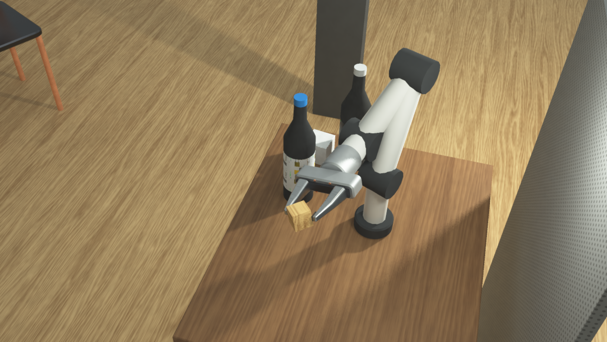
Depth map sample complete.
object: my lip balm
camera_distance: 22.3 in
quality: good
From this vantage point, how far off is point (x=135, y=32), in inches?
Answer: 146.3 in
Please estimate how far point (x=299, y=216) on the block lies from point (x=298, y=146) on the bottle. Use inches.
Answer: 12.3 in
